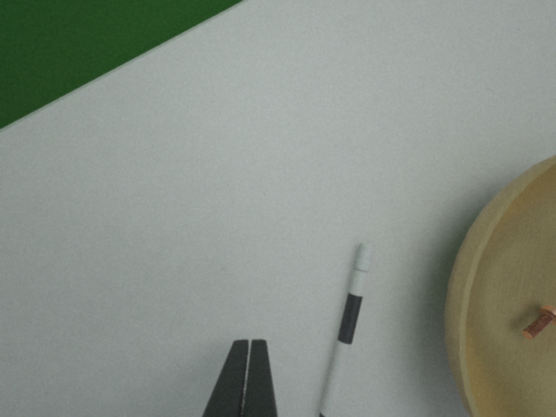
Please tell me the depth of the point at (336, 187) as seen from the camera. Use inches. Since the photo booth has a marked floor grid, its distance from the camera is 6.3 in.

6.3

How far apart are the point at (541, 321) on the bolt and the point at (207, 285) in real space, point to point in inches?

6.8

